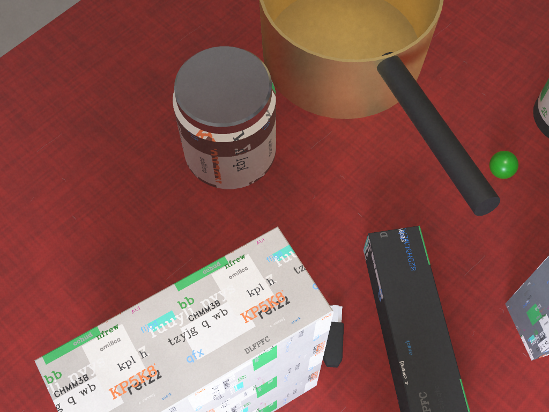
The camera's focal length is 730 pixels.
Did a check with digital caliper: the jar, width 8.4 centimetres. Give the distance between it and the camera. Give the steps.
Physical size = 8.4 cm (as stated)
Edge pixels: (176, 117), (275, 117)
Apparent size = 275 - 176 = 99 px
Depth = focal length * physical size / apparent size = 730 * 8.4 / 99 = 61.9 cm
